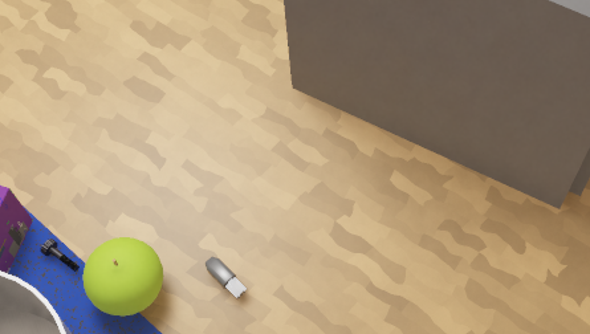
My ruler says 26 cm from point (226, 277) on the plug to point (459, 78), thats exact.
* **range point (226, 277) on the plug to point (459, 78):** 26 cm
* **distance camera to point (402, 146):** 94.5 cm
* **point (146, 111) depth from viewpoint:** 97.1 cm
